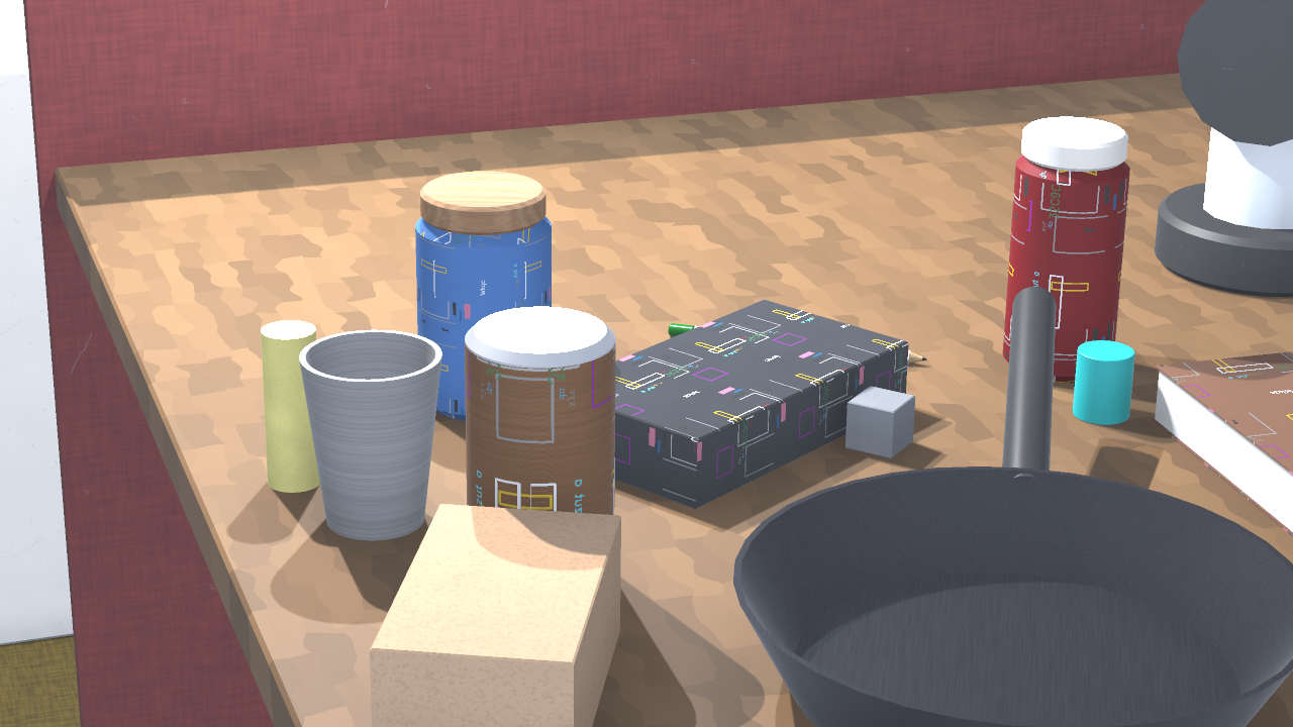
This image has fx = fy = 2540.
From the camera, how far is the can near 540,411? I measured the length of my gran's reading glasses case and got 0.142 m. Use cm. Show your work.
Physical size: about 9.1 cm
Endpoints: (539, 509), (540, 307)
Apparent size = sqrt((540 - 539)^2 + (509 - 307)^2) = 202 px
Depth = focal length * physical size / apparent size = 2540 * 9.1 / 202 = 114.4 cm
